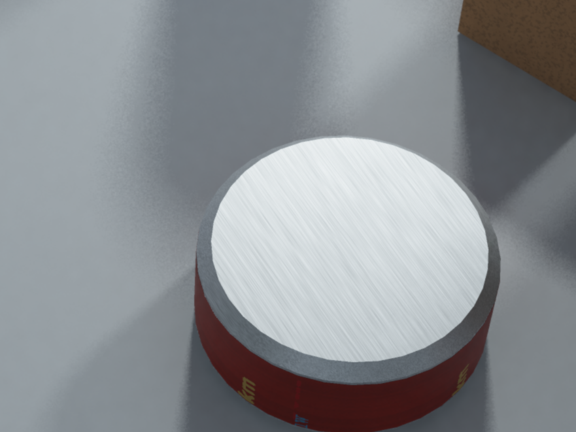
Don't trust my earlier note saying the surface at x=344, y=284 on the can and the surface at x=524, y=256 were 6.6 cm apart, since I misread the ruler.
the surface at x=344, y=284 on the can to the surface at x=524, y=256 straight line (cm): 7.6
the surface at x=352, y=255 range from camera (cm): 58
